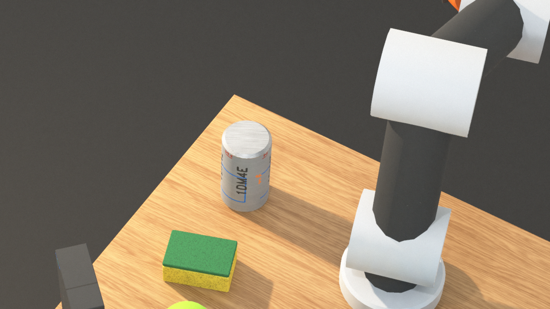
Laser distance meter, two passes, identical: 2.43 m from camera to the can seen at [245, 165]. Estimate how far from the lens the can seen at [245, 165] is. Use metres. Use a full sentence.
The z-distance from the camera to the can seen at [245, 165] is 2.43 meters.
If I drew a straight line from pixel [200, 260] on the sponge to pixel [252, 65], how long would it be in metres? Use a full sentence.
The segment joining pixel [200, 260] on the sponge and pixel [252, 65] has a length of 1.76 meters.
